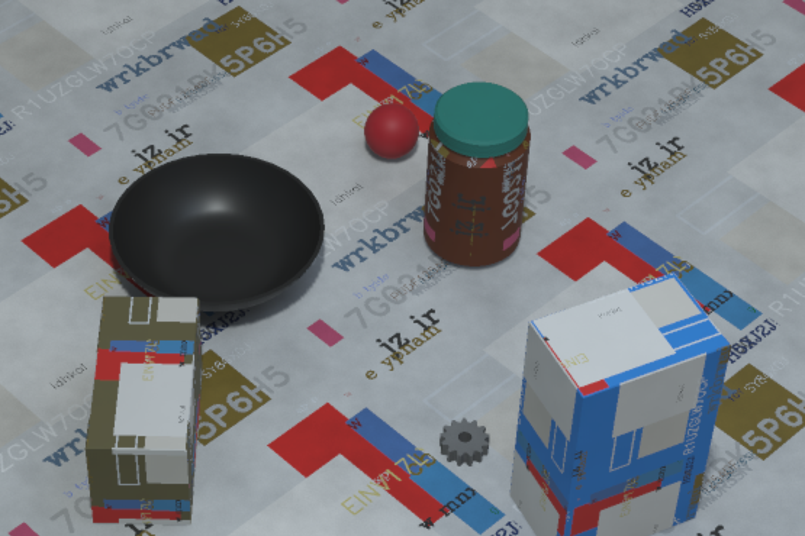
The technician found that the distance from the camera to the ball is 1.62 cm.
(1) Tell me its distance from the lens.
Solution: It looks closer to 1.62 m, so I'd double-check that 1.62 cm.
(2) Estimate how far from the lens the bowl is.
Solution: roughly 1.59 m
